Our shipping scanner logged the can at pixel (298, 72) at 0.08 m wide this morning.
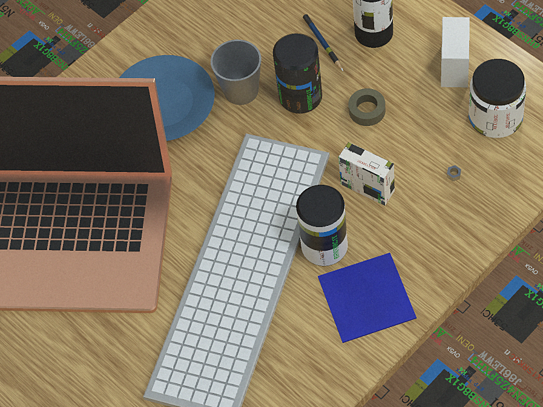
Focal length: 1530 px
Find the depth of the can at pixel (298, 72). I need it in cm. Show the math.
True size ≈ 8.0 cm (your figure)
Opposite edges: (276, 75), (320, 71)
Size in the image = sqrt((320 - 276)^2 + (75 - 71)^2) = 44 px
Depth = focal length * true size / size in the image = 1530 * 8.0 / 44 = 278.2 cm
